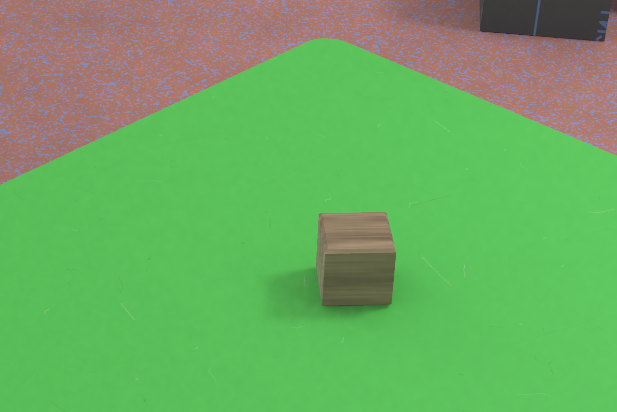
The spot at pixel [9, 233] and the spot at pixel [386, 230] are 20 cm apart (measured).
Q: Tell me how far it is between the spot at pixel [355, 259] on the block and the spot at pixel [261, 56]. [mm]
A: around 277 mm
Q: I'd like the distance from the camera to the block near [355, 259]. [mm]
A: around 622 mm
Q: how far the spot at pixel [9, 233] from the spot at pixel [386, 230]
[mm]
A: 200 mm
